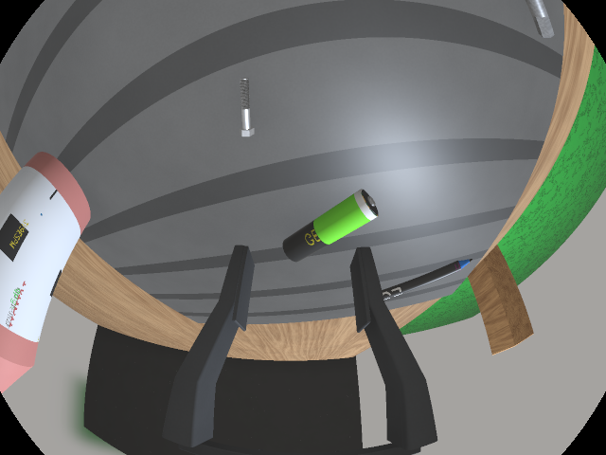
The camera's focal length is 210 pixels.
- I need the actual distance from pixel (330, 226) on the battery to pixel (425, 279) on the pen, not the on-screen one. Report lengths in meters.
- 0.121 metres
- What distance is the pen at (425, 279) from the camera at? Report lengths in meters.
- 0.159 metres
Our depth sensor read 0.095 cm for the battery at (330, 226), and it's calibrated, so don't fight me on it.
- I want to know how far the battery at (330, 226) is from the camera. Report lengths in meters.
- I think there's been a mix-up: it looks like 0.095 metres, not 0.095 cm.
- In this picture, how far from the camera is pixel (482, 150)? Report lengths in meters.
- 0.074 metres
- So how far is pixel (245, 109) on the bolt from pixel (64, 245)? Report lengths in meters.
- 0.133 metres
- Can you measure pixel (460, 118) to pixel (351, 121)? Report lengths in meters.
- 0.049 metres
